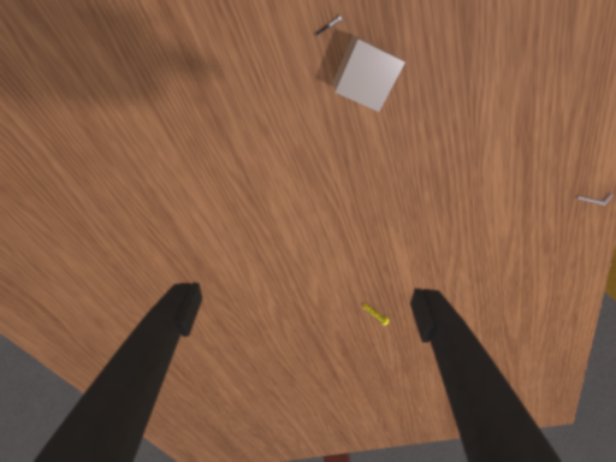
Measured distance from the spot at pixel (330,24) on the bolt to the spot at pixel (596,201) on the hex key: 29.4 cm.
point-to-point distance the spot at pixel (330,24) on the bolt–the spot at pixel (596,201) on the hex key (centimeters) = 29.4
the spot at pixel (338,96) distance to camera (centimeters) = 26.5
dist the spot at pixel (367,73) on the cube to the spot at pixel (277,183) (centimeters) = 12.7
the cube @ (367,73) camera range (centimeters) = 22.3
